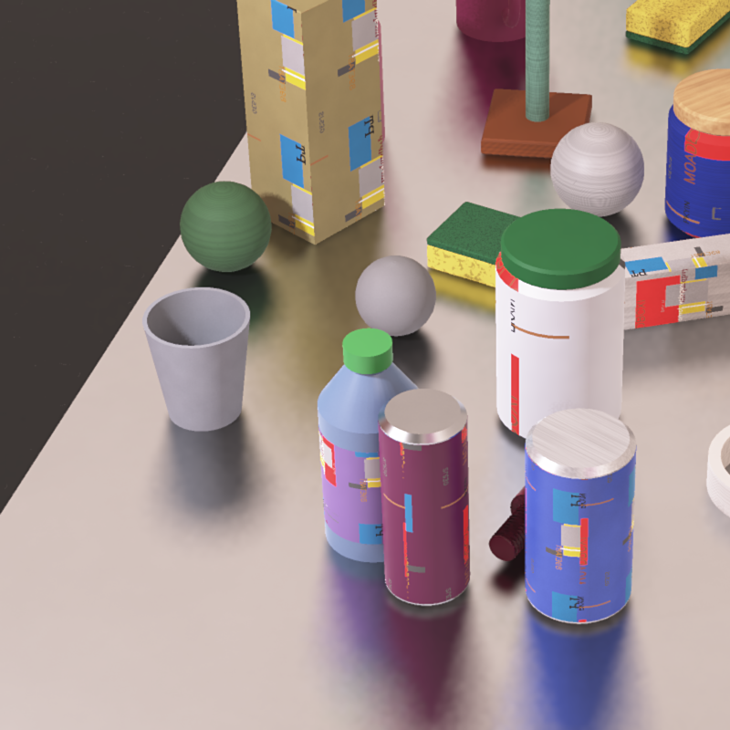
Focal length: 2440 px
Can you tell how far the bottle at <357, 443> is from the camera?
The distance between the lens and the bottle at <357, 443> is 1.49 m.

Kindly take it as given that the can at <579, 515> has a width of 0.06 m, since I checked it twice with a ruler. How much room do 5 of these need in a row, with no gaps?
That comes to 0.3 m.

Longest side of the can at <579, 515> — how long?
The longest visible dimension of the can at <579, 515> is 0.12 m.

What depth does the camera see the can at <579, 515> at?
The range from the camera to the can at <579, 515> is 1.34 m.

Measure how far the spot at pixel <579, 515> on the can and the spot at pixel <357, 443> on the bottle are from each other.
A straight line from the spot at pixel <579, 515> on the can to the spot at pixel <357, 443> on the bottle would be 0.14 m long.

